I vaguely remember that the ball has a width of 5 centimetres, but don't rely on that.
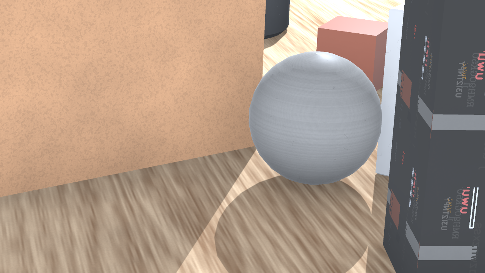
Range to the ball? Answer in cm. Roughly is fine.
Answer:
52 centimetres
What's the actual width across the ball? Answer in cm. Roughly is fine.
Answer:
6 centimetres
